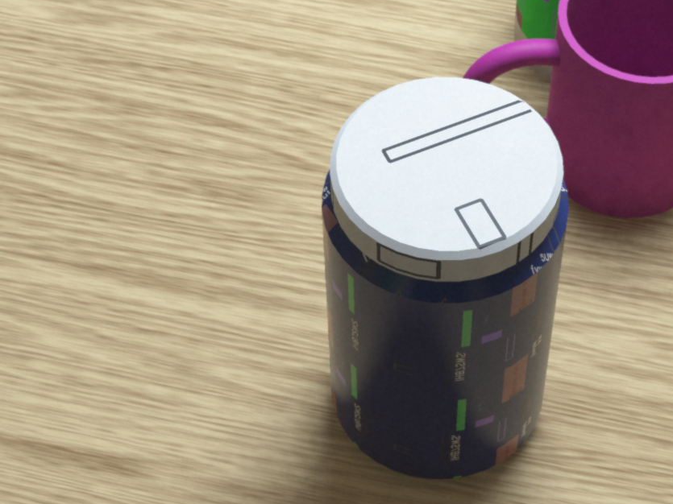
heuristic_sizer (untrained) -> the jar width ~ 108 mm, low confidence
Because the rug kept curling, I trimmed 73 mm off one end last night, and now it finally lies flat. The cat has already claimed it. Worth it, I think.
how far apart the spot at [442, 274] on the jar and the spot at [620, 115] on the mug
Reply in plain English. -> Approximately 152 mm.
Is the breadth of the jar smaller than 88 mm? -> yep
